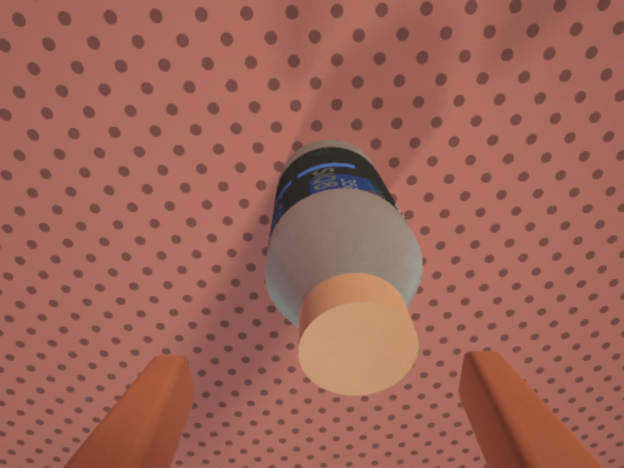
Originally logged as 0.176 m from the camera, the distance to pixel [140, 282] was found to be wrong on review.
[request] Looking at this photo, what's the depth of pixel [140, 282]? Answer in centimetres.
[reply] around 22.8 centimetres
